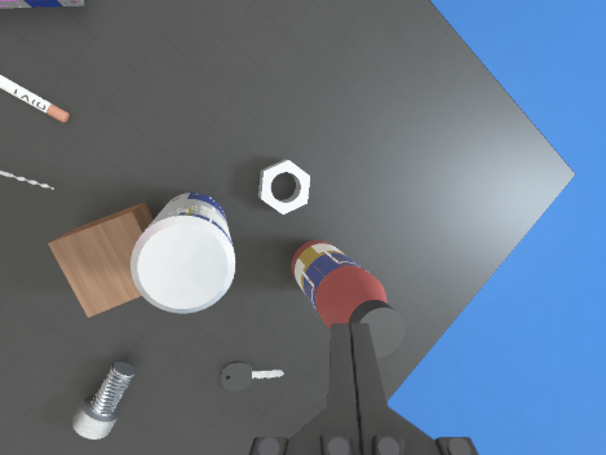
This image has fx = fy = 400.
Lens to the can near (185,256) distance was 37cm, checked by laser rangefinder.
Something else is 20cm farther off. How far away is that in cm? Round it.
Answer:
57cm.
